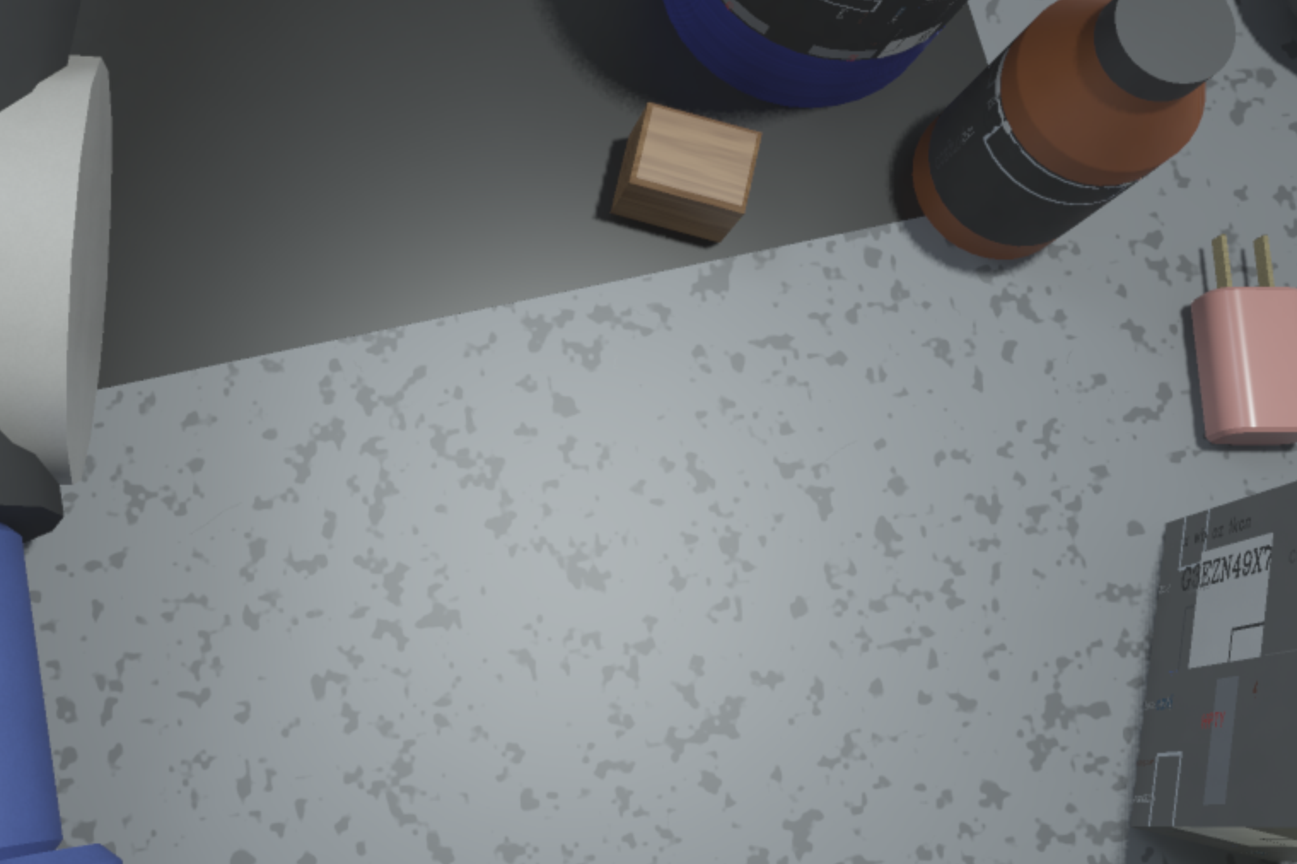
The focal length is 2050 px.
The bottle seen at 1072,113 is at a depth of 520mm.
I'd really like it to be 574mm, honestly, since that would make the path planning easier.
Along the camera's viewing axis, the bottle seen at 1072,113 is 520mm out.
